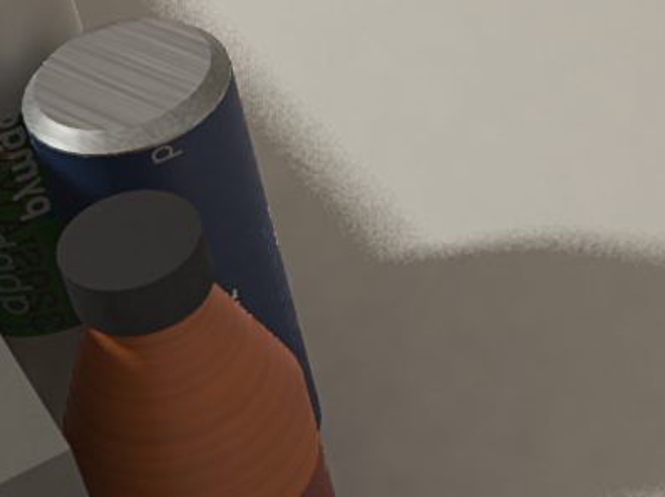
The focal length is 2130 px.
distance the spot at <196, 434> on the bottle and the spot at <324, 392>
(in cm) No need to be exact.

18

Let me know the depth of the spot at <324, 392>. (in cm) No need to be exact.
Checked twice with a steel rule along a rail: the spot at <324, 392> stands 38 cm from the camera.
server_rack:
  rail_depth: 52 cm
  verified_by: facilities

38

